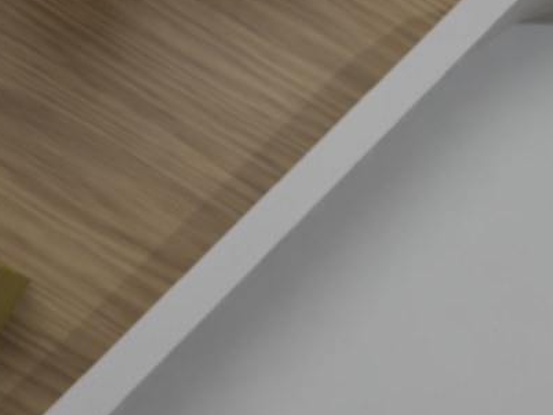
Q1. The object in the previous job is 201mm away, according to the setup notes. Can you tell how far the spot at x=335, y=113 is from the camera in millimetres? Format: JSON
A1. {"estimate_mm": 184}

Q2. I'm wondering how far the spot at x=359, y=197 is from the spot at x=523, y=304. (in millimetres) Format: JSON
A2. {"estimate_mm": 43}

